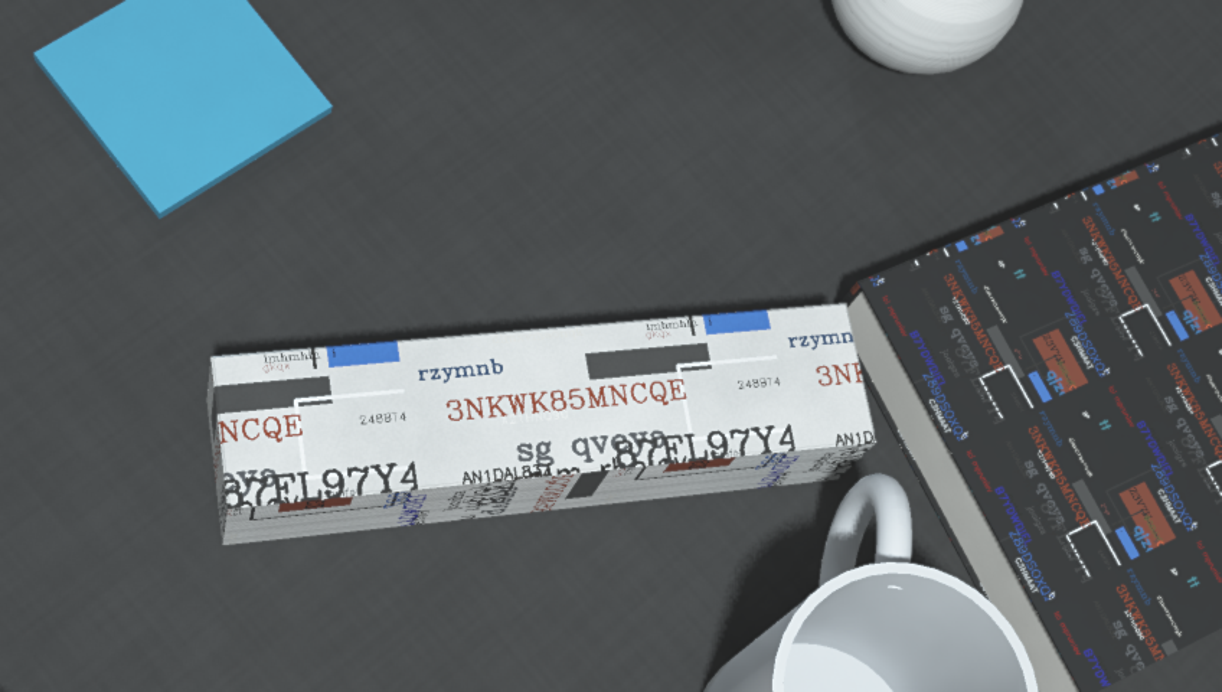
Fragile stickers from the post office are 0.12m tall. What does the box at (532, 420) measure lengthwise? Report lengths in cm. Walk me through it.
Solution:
Depth ≈ 61.1 cm
Opposite edges: (212, 451), (862, 381)
Size in the image = √((862 - 212)² + (451 - 381)²) = 654 px
Focal length ≈ 2070 px
True size = depth · size in the image / focal length = 61.1 · 654 / 2070 = 19.3 cm
